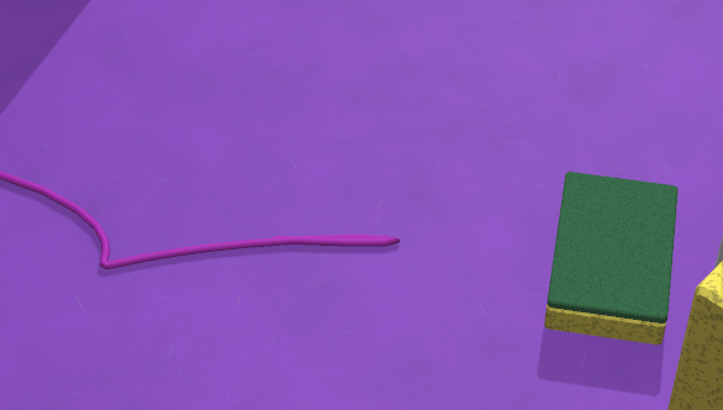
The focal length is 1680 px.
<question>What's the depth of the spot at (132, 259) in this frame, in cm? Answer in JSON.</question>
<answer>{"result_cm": 100.1}</answer>
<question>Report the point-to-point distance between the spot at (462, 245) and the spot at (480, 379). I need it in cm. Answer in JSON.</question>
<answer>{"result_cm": 10.1}</answer>
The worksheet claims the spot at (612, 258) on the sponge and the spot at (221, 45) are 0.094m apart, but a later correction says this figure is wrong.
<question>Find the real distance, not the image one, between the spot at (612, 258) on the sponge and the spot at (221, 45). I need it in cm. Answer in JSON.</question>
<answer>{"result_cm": 32.1}</answer>
